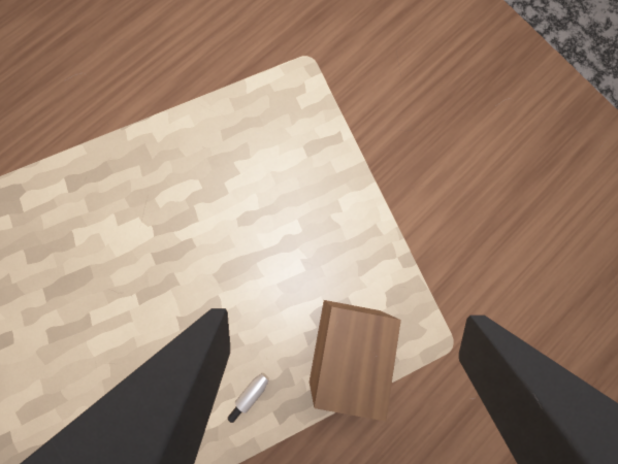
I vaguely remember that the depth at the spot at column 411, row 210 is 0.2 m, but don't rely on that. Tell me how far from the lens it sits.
0.244 m
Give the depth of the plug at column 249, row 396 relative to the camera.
0.21 m
